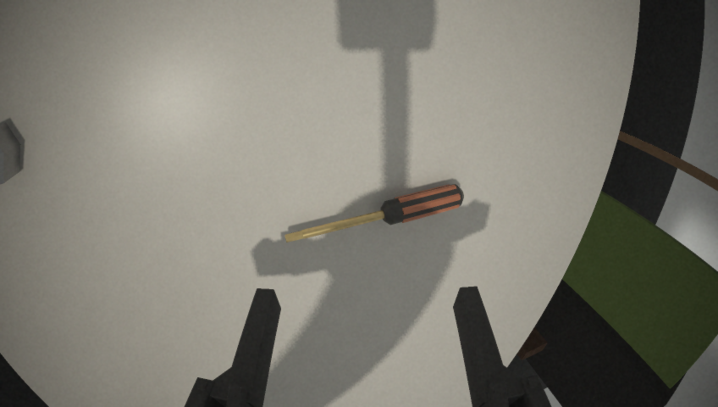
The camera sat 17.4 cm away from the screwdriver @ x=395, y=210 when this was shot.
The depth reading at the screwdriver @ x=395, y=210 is 17.4 cm.
